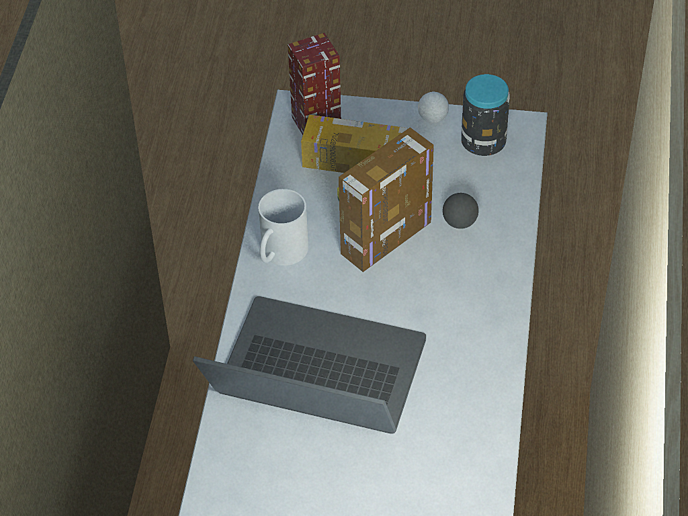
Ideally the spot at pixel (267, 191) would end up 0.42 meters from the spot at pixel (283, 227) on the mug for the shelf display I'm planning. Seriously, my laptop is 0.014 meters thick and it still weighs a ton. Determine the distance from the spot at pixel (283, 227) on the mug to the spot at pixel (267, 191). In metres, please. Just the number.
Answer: 0.21
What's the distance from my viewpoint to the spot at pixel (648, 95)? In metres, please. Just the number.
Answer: 2.96
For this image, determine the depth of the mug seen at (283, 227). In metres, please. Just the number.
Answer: 2.97
